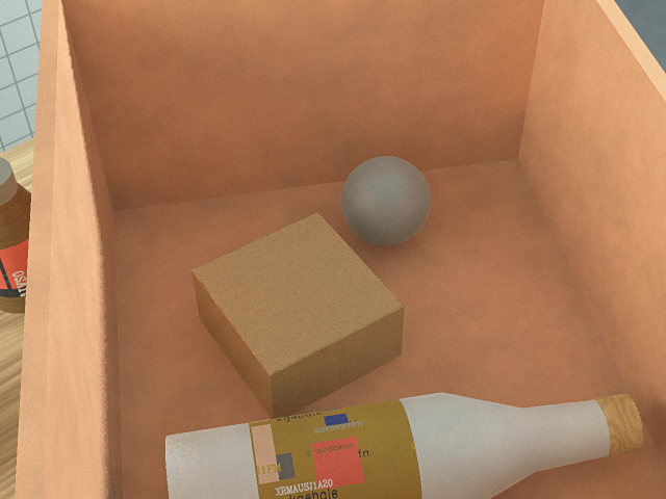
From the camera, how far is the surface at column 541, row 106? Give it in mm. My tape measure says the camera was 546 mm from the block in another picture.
614 mm
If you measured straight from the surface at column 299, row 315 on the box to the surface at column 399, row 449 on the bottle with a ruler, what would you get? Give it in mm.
105 mm
